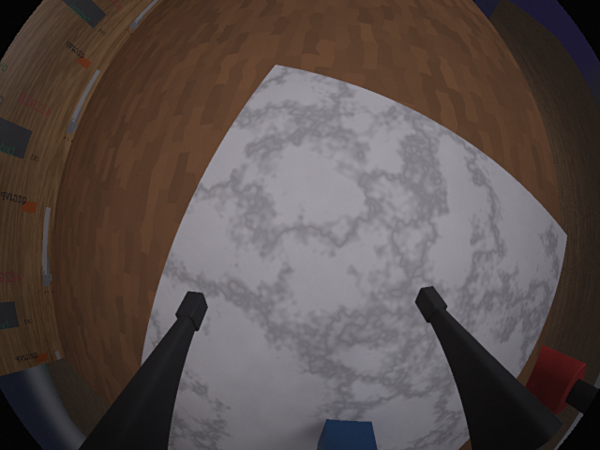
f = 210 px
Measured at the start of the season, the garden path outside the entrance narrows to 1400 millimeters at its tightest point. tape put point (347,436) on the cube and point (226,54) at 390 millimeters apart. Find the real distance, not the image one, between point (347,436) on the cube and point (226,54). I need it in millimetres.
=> 390 millimeters
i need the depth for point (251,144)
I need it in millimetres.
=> about 159 millimeters
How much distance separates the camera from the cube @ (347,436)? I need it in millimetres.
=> about 105 millimeters
